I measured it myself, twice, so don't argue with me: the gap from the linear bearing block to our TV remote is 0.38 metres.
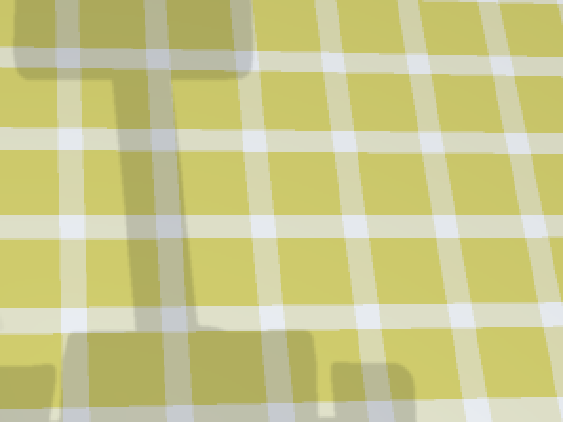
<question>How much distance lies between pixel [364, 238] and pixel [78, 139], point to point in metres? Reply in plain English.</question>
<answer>From pixel [364, 238] to pixel [78, 139] it is 0.09 metres.</answer>
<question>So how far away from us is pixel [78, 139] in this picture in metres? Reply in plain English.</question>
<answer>The distance from the camera to pixel [78, 139] is 0.33 metres.</answer>
